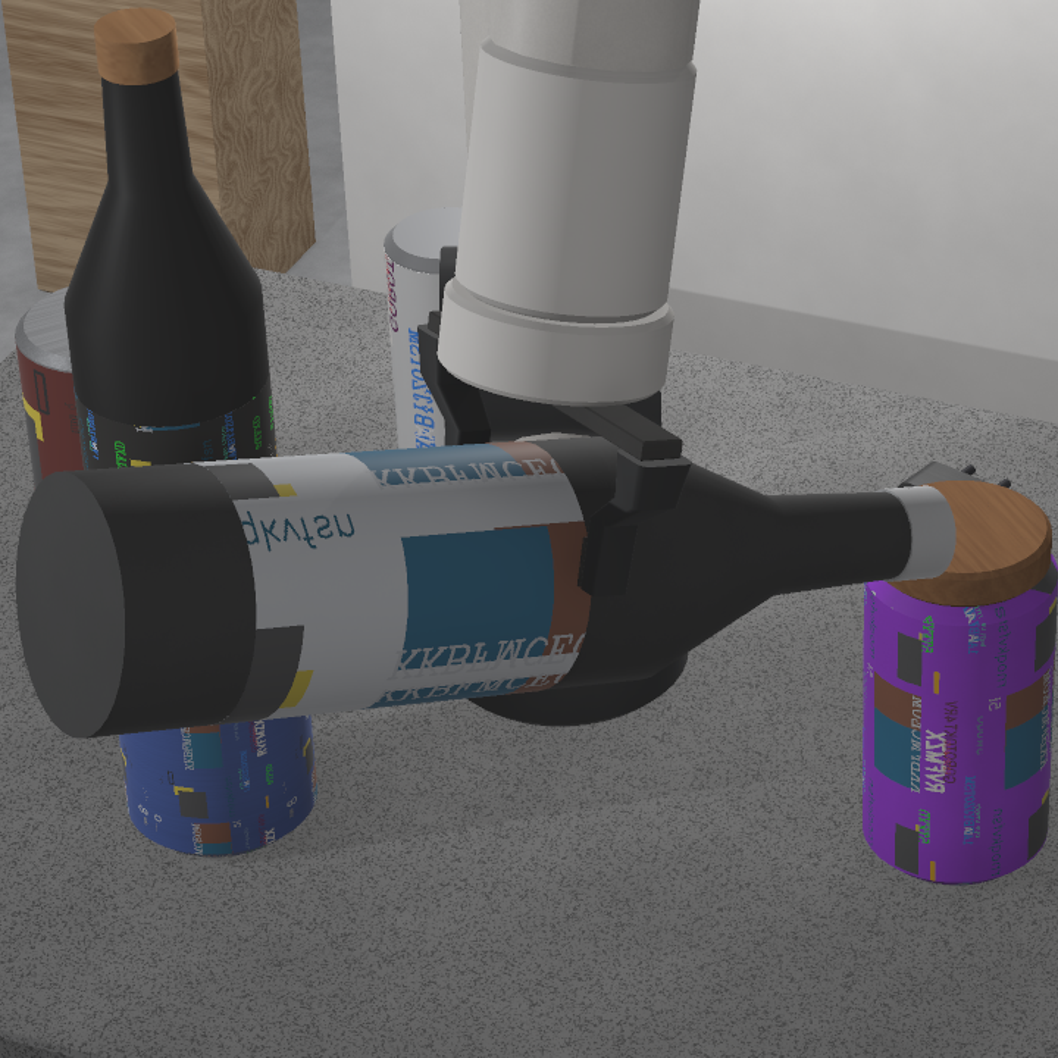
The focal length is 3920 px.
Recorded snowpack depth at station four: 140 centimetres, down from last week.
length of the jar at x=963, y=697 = 15.4 centimetres
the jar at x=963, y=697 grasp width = 7 centimetres
